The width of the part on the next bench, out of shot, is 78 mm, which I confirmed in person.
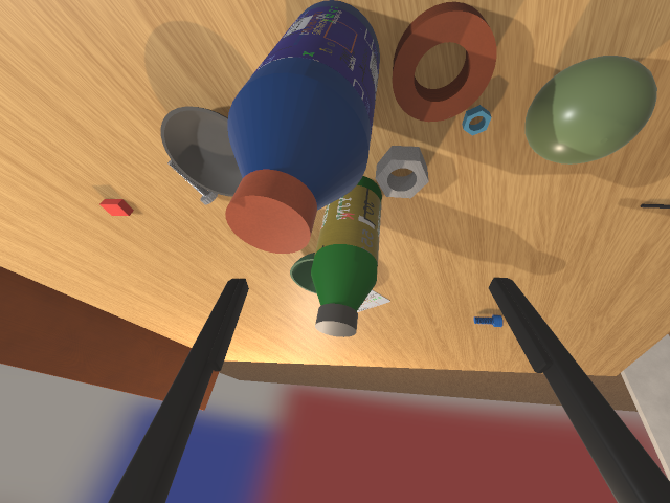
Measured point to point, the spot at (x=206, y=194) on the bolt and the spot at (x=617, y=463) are 323 mm apart.
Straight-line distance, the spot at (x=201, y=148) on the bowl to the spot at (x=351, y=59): 186 mm.
